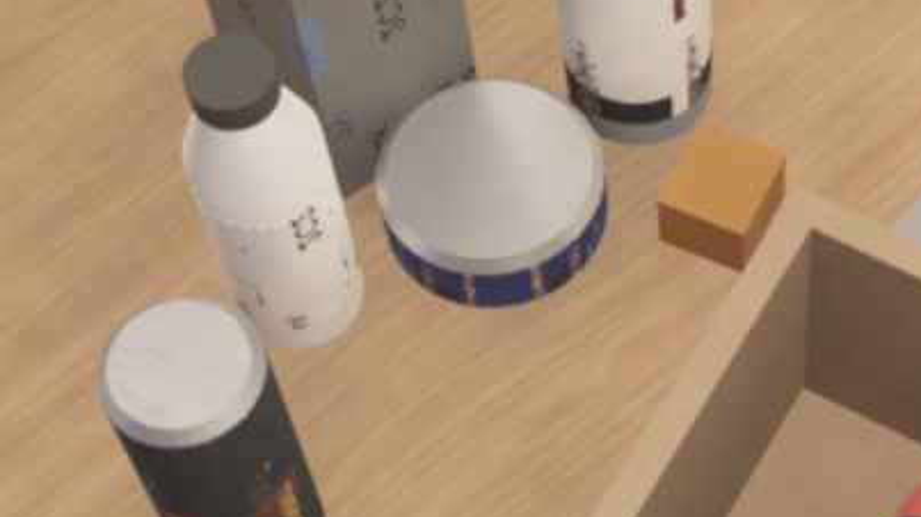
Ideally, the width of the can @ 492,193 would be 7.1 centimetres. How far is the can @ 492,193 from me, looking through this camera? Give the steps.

True size ≈ 8.3 cm
Opposite edges: (379, 209), (603, 177)
Size in the image = √((603 − 379)² + (209 − 177)²) = 226 px
Focal length ≈ 2500 px
Distance from the camera = focal length × true size ÷ size in the image = 2500 × 8.3 ÷ 226 = 91.8 cm
